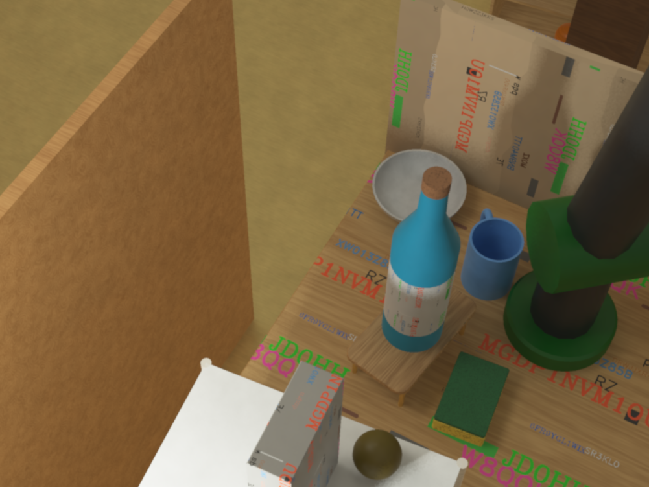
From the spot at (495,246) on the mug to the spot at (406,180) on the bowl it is 0.175 metres.
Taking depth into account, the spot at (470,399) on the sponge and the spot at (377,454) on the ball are 0.392 metres apart.
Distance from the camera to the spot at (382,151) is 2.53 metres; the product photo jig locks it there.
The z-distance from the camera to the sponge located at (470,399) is 1.341 metres.
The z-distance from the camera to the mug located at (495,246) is 1.468 metres.
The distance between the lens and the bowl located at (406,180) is 1.564 metres.
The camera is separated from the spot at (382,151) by 2.53 metres.
